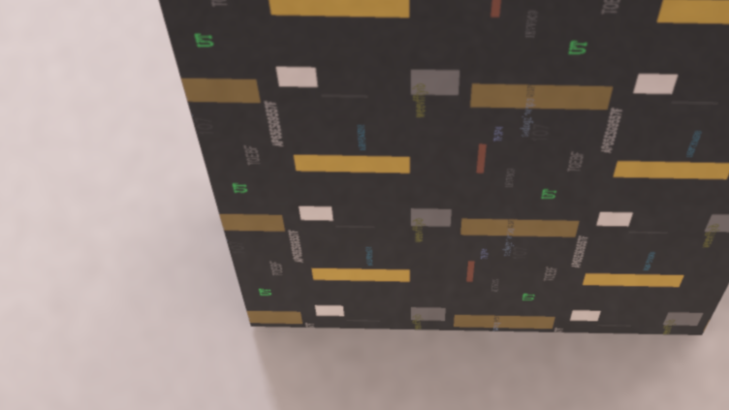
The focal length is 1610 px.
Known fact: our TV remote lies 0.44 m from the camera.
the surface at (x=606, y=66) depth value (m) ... 0.227
